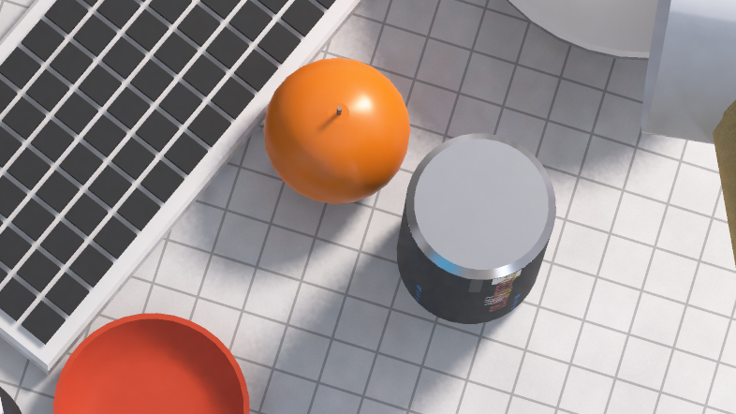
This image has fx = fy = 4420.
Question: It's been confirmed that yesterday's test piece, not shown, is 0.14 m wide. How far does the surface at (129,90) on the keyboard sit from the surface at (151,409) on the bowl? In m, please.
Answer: 0.17

